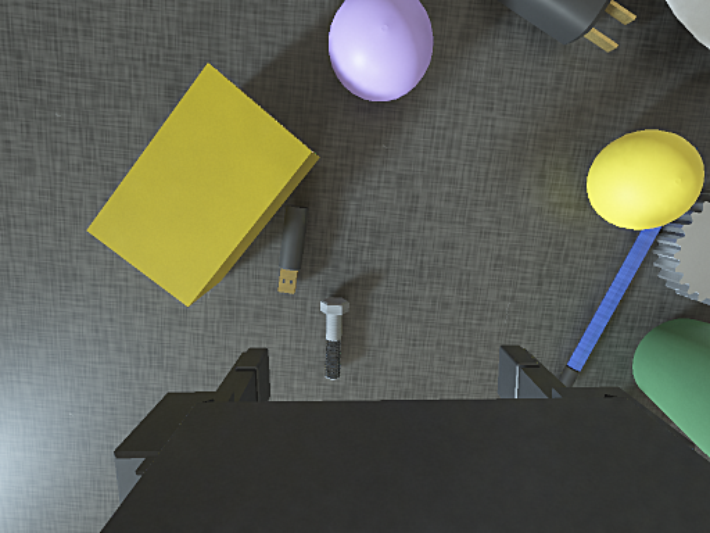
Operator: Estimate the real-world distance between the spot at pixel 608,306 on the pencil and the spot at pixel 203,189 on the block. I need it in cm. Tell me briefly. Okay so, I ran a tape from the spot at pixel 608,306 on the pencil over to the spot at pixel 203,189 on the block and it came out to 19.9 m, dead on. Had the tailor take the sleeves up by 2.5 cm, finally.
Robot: It looks closer to 19.9 cm, so I'd double-check that 19.9 m.
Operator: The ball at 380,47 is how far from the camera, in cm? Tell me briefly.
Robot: Around 15.8 cm.
